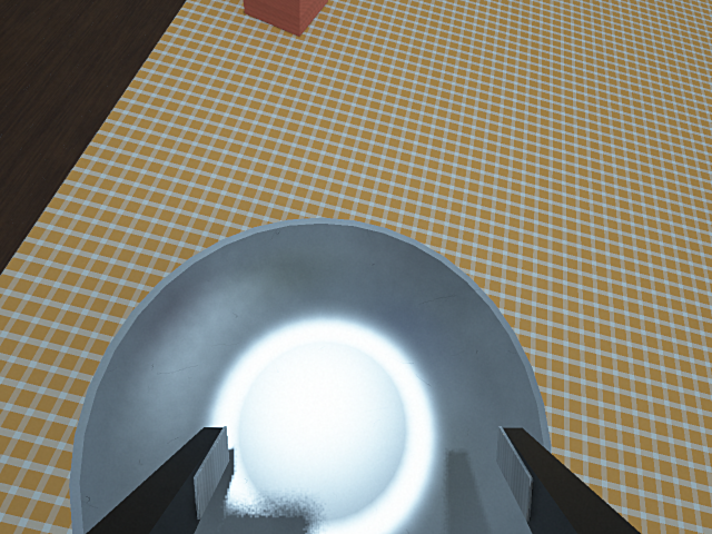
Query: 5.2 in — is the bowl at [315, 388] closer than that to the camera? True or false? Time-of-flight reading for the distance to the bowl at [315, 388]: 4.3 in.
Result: True
